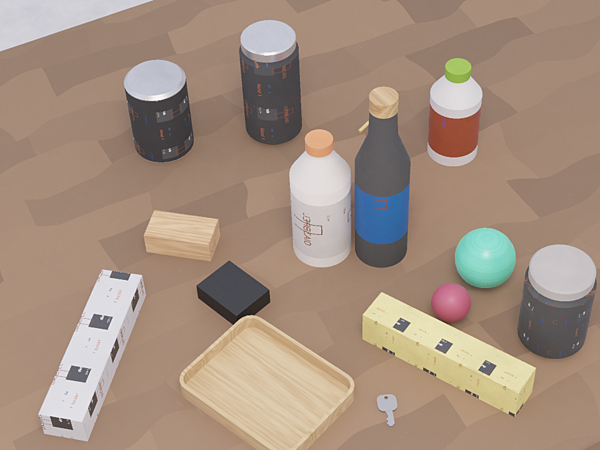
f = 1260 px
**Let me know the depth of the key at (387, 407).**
4.3 ft

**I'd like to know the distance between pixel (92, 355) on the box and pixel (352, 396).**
0.9 ft

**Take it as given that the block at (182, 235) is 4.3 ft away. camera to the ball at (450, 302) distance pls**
4 ft

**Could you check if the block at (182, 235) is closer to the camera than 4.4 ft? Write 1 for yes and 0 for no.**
1

